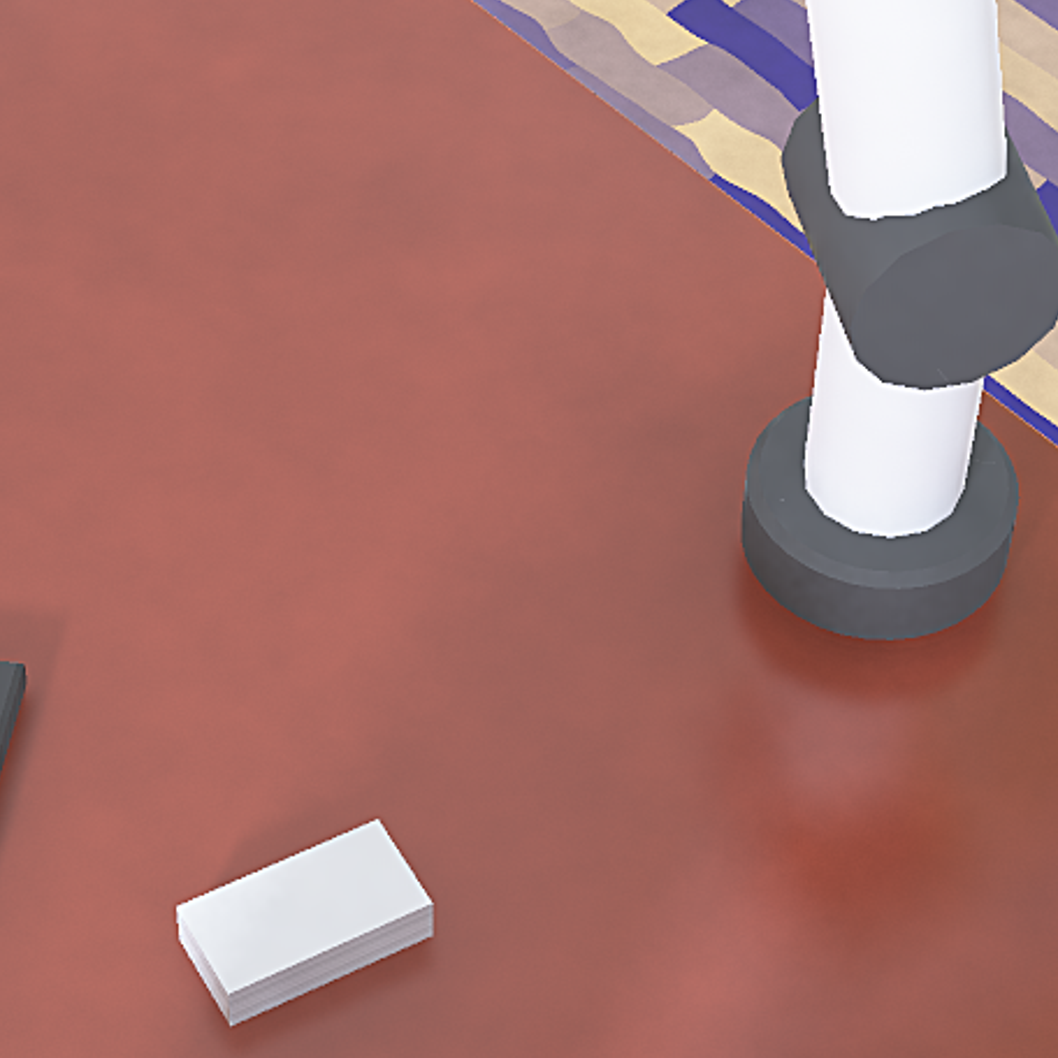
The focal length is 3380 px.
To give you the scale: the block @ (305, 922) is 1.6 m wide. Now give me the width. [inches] I think there's been a mix-up: it looks like 1.6 in, not 1.6 m.
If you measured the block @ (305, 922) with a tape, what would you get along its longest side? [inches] 2.9 in.
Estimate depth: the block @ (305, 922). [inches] 41.2 in.
